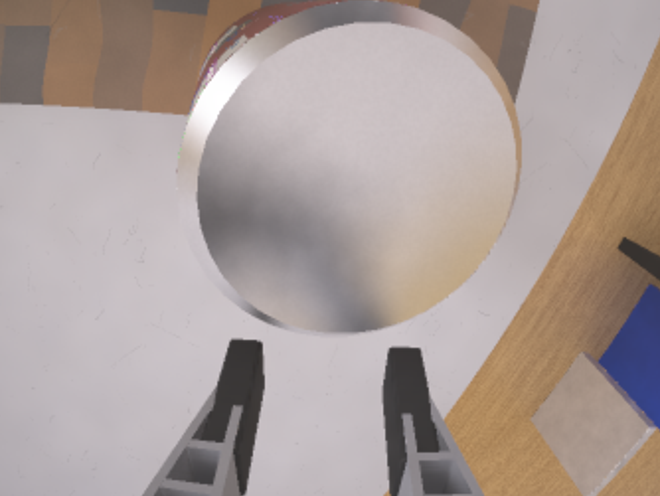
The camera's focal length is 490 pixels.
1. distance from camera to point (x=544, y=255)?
26 cm
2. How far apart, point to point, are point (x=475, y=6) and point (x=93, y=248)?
19.7 cm
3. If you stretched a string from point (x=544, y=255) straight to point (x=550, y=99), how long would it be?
9 cm
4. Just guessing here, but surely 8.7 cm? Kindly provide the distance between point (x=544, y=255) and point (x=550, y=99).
9 cm
